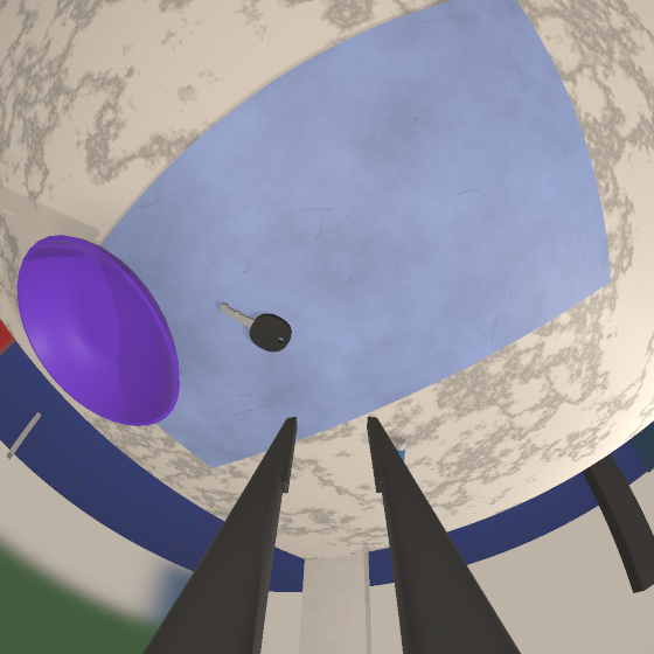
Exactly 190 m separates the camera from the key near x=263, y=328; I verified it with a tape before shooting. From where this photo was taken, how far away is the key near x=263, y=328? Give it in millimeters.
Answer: Roughly 186 millimetres. The 190 m figure must have the wrong number or unit.
